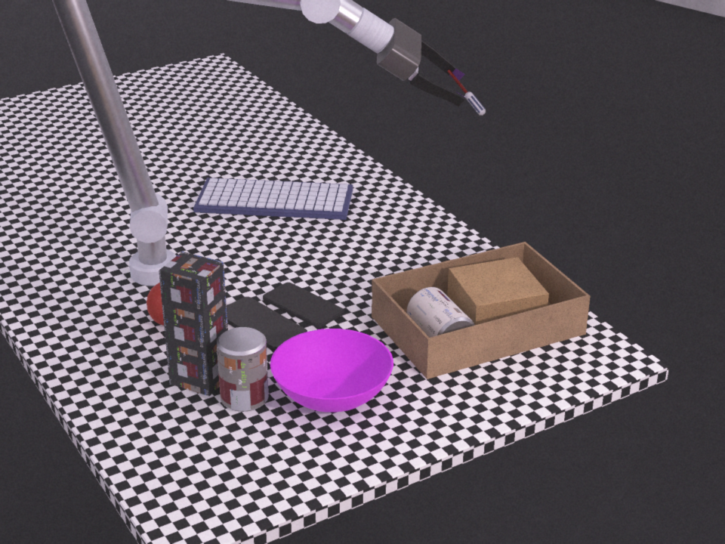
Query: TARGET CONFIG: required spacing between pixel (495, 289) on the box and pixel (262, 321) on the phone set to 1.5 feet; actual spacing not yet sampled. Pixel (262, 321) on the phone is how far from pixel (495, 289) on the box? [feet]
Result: It comes to 1.3 feet.
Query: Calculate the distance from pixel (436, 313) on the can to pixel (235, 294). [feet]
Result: Approximately 1.3 feet.
